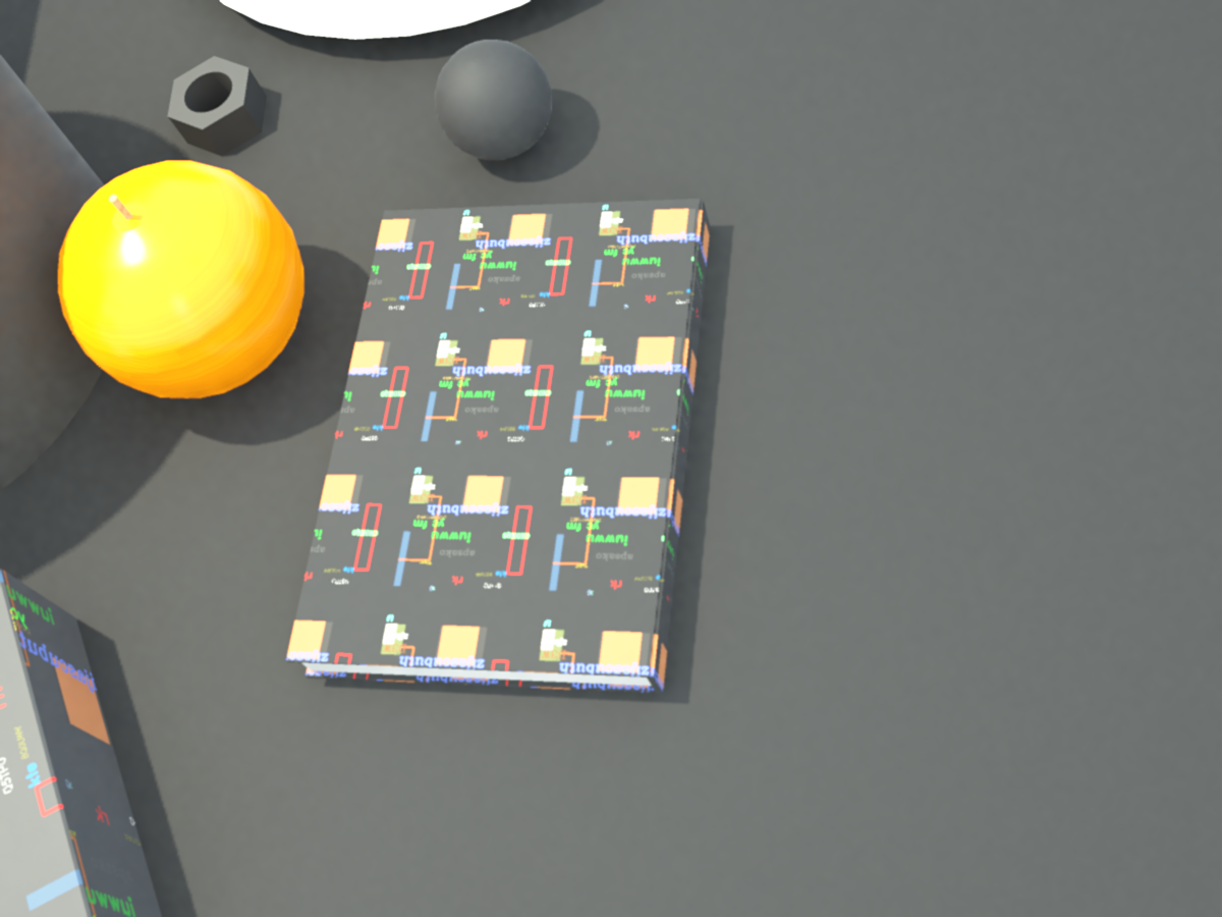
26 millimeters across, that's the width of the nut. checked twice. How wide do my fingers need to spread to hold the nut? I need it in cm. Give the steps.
Real size = 2.6 cm, as given
Answer: 2.6 cm
